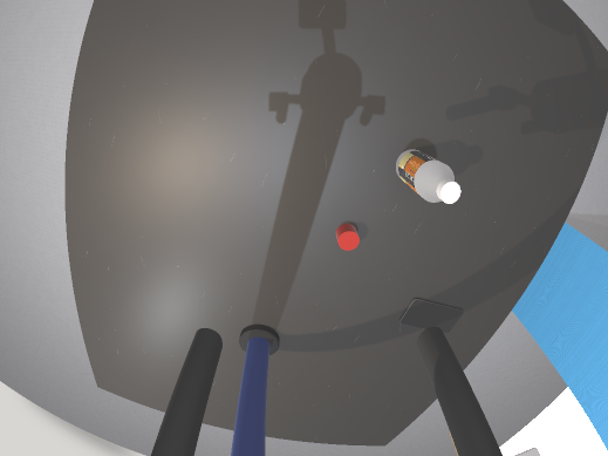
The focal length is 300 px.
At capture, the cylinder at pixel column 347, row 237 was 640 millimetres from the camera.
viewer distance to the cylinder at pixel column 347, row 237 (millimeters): 640
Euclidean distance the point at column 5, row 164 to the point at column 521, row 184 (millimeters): 3425
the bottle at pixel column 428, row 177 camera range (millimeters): 478
